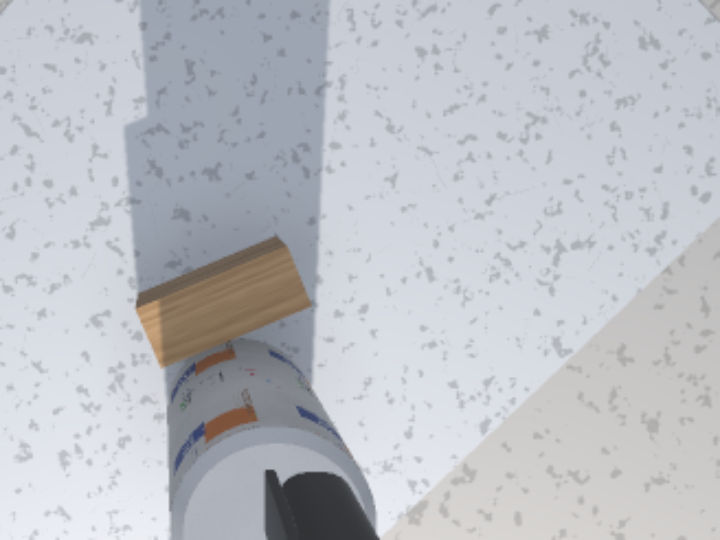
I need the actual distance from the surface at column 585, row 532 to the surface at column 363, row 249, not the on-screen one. 17.1 centimeters
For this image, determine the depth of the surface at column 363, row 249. 38.9 centimeters
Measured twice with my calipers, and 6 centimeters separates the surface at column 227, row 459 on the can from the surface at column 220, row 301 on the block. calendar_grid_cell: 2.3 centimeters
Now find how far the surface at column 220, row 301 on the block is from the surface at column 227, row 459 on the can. 6 centimeters
